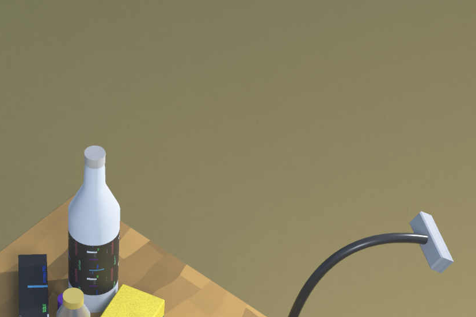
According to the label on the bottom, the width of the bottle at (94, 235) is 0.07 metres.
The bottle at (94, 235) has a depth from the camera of 2.2 metres.
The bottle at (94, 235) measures 0.07 metres across.
